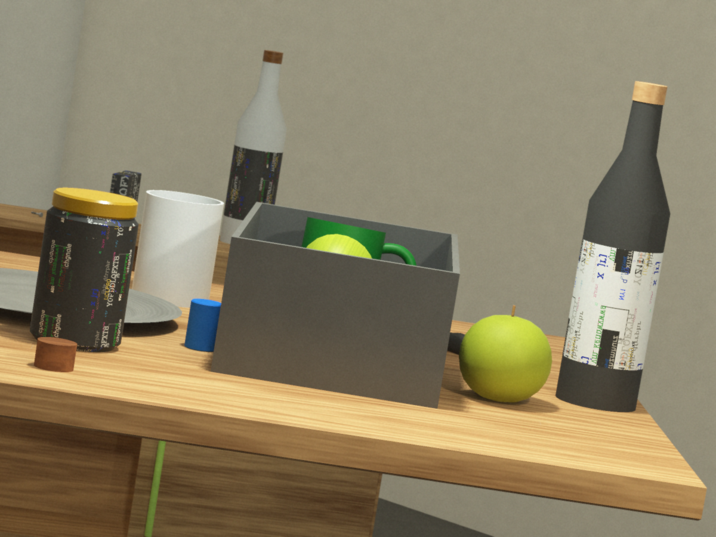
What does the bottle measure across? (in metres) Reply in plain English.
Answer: Around 0.07 m, I'd say.
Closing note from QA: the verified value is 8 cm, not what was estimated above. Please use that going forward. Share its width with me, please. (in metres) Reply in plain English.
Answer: 0.08 m
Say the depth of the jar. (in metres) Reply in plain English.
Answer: That's 2.31 m.
